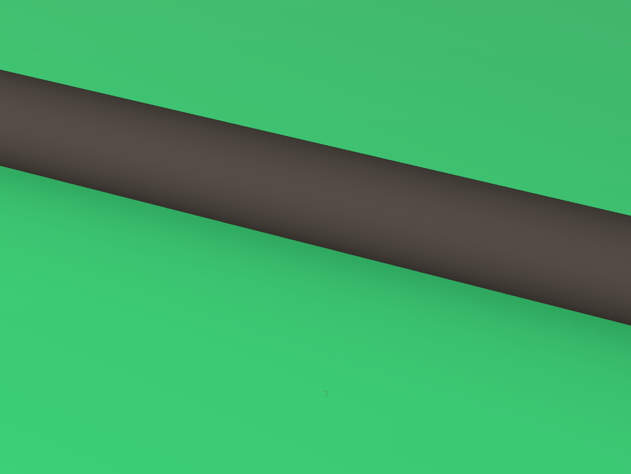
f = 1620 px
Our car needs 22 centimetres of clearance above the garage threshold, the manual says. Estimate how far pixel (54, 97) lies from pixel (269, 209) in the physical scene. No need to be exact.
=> 7 centimetres
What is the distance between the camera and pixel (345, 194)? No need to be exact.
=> 39 centimetres
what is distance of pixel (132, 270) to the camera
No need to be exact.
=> 39 centimetres
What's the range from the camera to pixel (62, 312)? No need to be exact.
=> 37 centimetres
